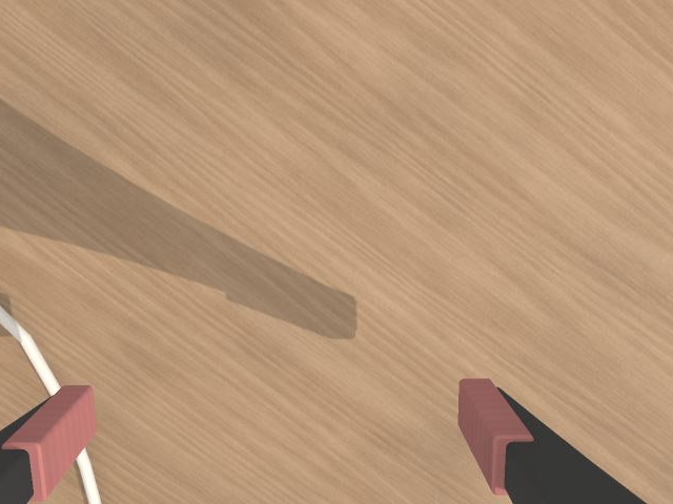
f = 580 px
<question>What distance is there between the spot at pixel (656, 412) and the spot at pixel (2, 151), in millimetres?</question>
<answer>190</answer>
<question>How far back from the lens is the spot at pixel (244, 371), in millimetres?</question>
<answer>162</answer>
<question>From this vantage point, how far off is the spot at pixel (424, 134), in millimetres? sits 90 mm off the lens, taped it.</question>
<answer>90</answer>
